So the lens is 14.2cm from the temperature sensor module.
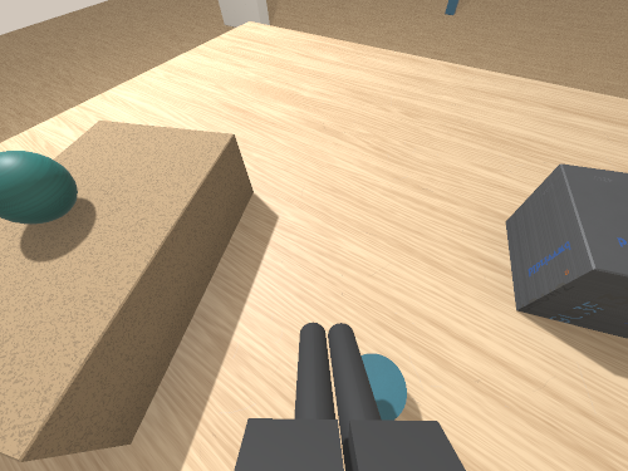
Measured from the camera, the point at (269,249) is 22.7cm away.
